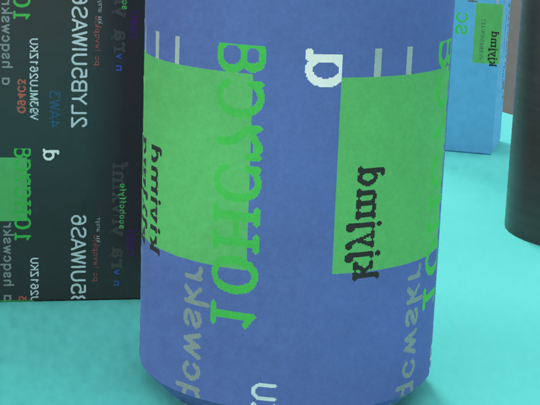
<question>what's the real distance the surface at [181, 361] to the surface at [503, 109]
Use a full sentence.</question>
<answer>The 3D distance between the surface at [181, 361] and the surface at [503, 109] comes to 1781 millimetres.</answer>
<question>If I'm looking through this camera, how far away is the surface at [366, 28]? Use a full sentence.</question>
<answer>The distance between the lens and the surface at [366, 28] is 315 millimetres.</answer>
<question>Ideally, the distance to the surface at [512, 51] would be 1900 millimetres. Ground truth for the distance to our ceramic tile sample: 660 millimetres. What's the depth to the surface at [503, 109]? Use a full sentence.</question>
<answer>The distance between the lens and the surface at [503, 109] is 2078 millimetres.</answer>
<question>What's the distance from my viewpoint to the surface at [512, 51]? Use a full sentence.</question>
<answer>The camera is separated from the surface at [512, 51] by 2047 millimetres.</answer>
